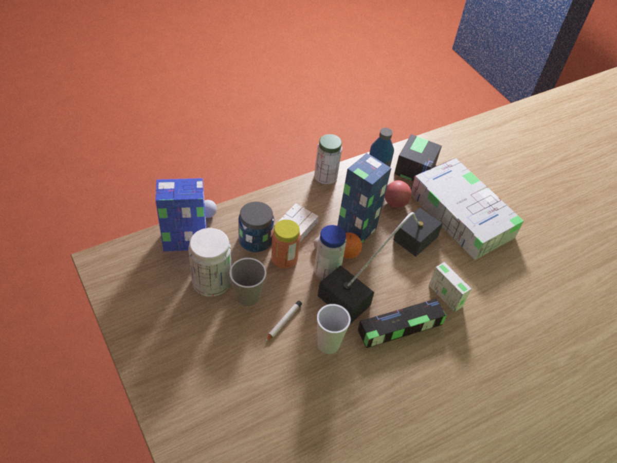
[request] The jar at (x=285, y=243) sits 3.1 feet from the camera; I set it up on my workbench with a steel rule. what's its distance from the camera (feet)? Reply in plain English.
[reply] The depth is 3.1 feet.
